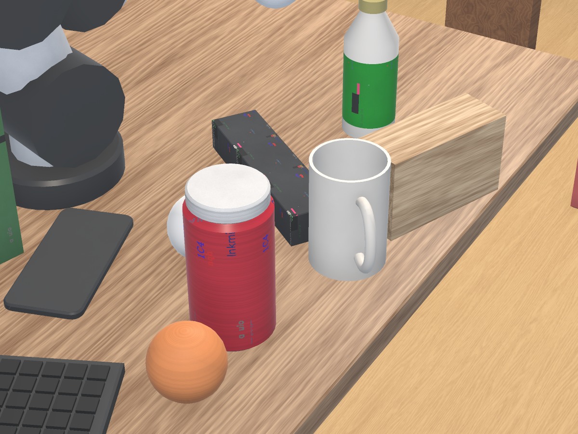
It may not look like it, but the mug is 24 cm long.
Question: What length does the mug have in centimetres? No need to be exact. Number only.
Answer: 24

